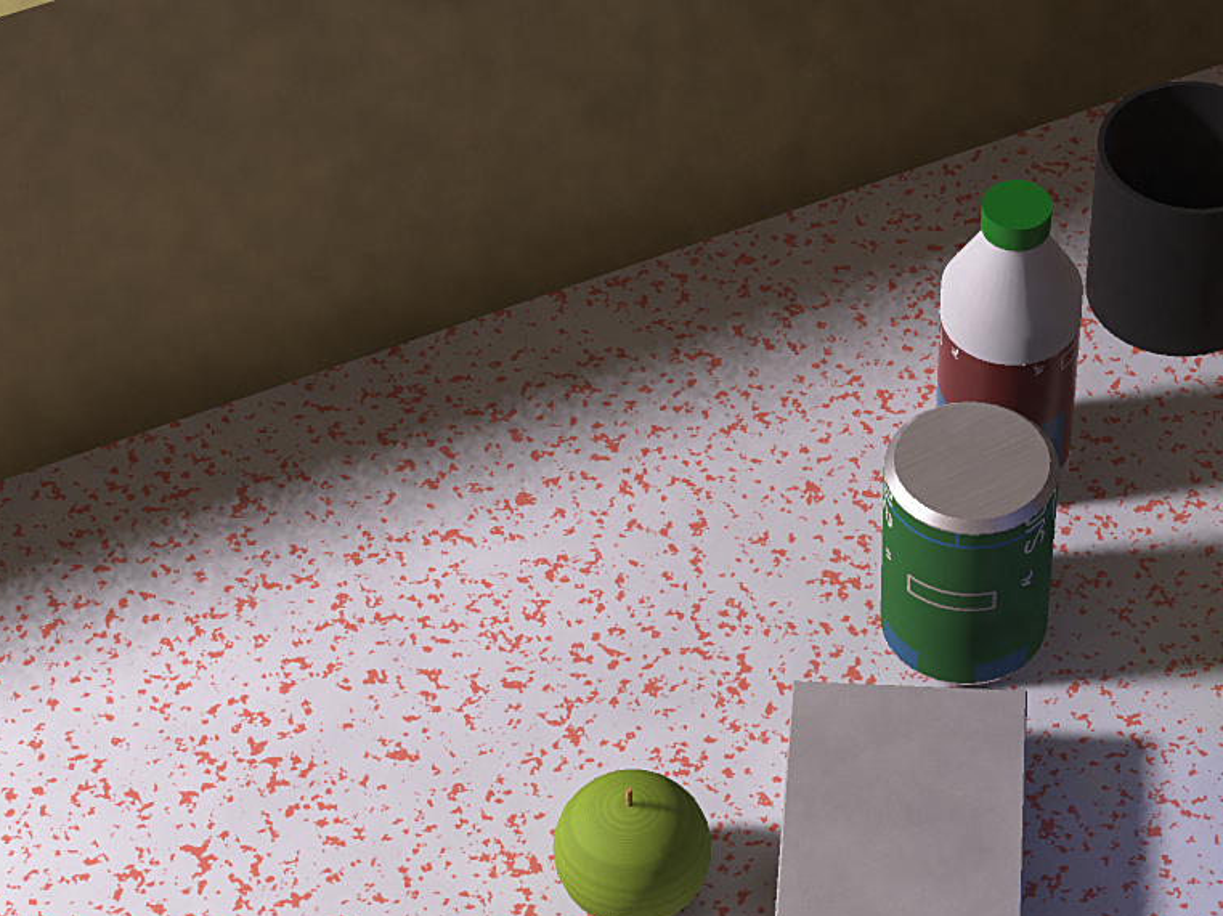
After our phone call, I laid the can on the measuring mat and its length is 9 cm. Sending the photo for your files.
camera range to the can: 114 cm.
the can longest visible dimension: 9 cm.
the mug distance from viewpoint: 125 cm.
